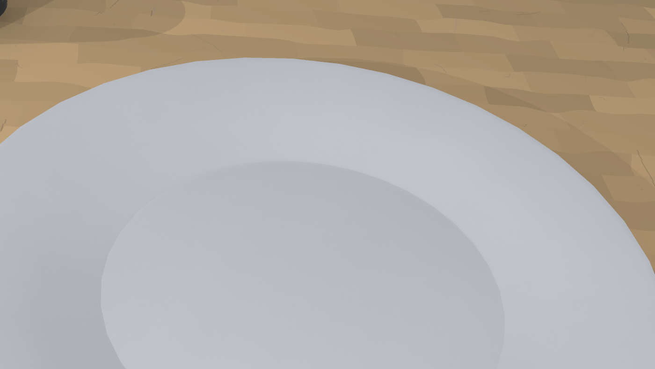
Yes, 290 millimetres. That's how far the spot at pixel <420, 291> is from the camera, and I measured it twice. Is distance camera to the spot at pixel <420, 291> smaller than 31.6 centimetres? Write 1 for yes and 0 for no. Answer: 1
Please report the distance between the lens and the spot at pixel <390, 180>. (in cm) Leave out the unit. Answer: 33.2
